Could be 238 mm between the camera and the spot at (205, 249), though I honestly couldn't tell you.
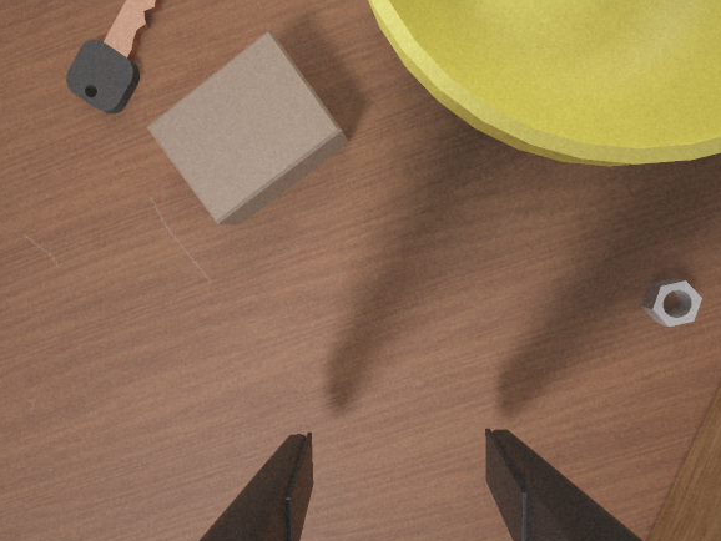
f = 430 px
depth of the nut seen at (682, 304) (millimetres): 131
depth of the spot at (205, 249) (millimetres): 145
